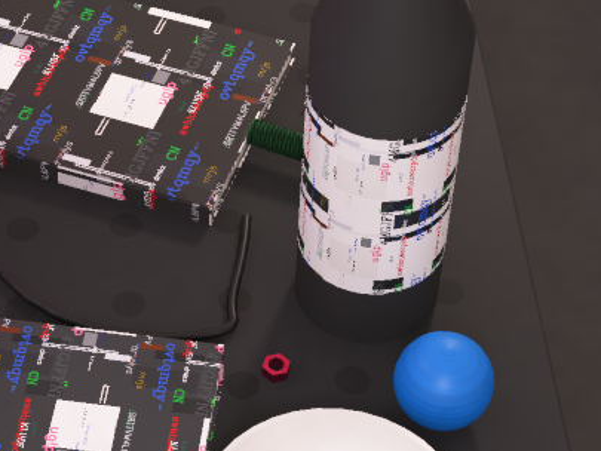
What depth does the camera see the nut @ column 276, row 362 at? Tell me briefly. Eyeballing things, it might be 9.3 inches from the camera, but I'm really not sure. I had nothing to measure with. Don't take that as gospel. 38.7 inches, roughly.
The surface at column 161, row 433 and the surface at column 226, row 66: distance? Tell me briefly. Somewhere around 10.9 inches.
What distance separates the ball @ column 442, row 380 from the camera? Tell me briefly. Roughly 36.5 inches.
